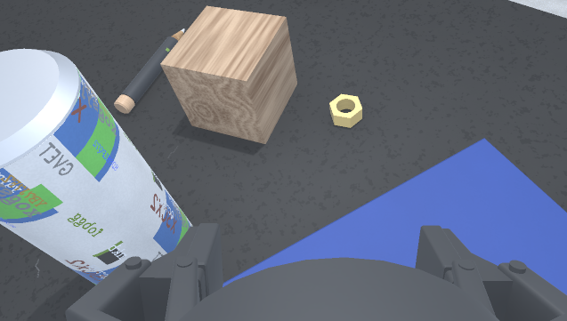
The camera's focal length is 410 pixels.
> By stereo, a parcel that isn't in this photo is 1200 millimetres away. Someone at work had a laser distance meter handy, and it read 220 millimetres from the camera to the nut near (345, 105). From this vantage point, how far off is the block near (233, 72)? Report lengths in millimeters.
184
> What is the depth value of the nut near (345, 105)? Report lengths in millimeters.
220
